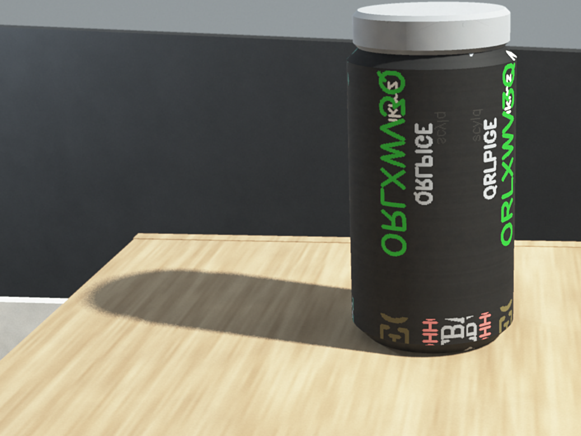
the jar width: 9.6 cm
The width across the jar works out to 9.6 cm.
